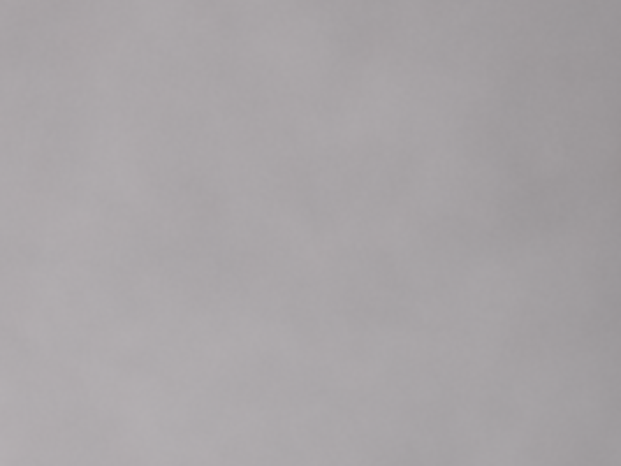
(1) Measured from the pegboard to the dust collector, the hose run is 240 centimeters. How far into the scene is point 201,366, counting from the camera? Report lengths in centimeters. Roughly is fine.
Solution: Approx. 21 centimeters.
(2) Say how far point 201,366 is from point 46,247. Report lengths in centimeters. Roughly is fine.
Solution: Approx. 5 centimeters.
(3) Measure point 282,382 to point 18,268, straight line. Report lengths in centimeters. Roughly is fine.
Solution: Approx. 7 centimeters.
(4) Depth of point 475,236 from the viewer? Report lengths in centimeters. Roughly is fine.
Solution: Approx. 20 centimeters.
